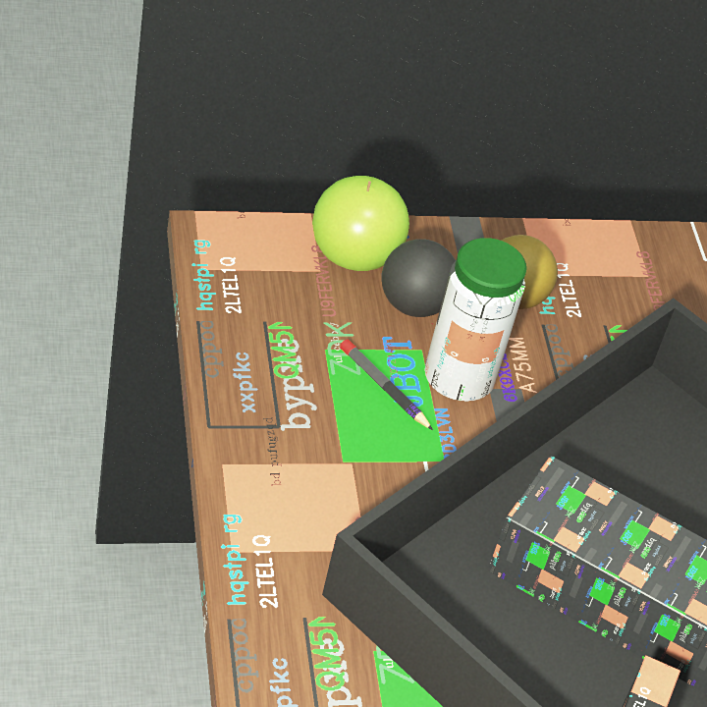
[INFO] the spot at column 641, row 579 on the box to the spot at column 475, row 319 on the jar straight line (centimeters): 25
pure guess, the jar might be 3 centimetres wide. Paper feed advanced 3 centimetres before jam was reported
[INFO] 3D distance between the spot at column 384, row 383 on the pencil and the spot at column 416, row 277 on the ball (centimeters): 10
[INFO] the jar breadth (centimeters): 6
